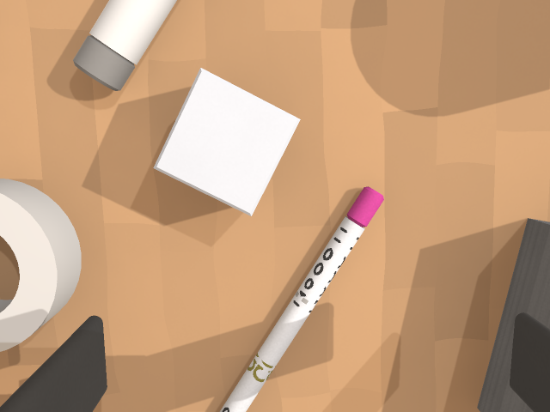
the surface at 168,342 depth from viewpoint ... 16.4 centimetres
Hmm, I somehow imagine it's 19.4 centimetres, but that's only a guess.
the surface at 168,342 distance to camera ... 16.4 centimetres
